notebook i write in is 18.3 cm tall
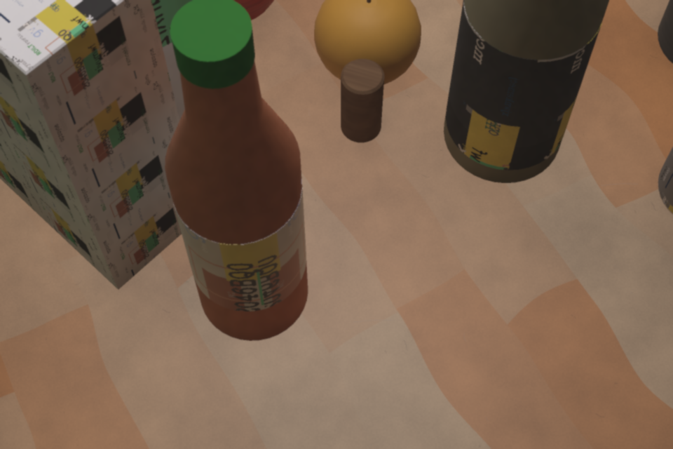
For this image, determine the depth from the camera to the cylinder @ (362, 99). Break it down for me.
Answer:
Physical size ~ 2.3 cm
Edge pixels: (341, 101), (382, 101)
Apparent size = 382 - 341 = 41 px
Focal length ~ 1090 px
Depth = focal length * physical size / apparent size = 1090 * 2.3 / 41 = 61.1 cm
